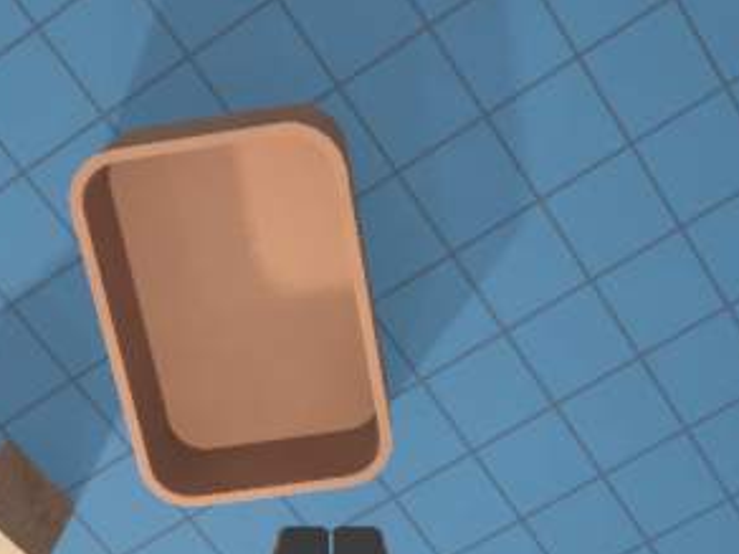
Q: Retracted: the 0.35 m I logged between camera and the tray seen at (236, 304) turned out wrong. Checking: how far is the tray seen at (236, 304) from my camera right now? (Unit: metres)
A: about 0.328 m
